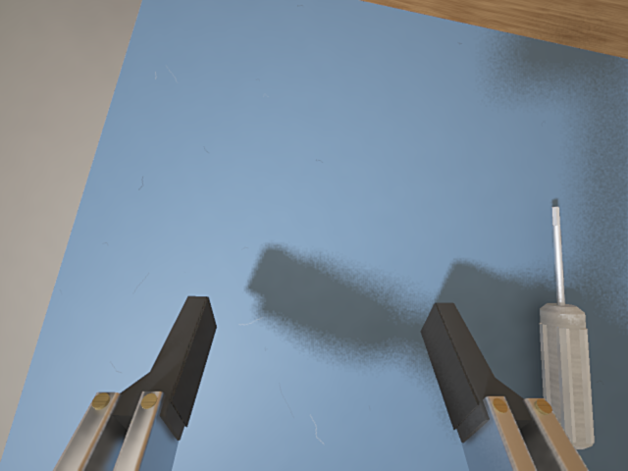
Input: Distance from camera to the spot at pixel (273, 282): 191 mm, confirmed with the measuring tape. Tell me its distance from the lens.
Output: 191 mm.
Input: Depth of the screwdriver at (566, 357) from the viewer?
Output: Approx. 161 mm.
